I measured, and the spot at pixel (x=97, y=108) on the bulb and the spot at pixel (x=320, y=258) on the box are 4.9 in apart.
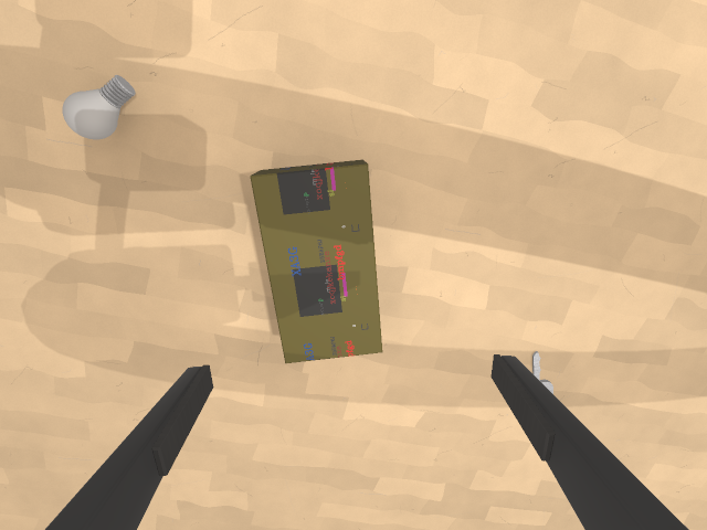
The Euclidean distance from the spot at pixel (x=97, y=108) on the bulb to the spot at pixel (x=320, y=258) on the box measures 4.9 in.
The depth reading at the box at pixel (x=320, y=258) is 7.4 in.
